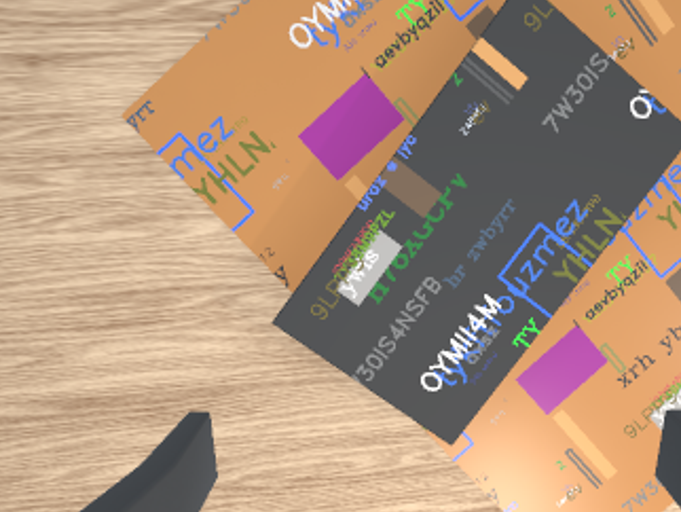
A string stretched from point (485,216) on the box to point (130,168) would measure 0.2 meters.
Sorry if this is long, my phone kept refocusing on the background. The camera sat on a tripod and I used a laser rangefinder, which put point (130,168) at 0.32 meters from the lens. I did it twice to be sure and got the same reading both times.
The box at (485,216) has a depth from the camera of 0.29 meters.
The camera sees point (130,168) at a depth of 0.32 meters.
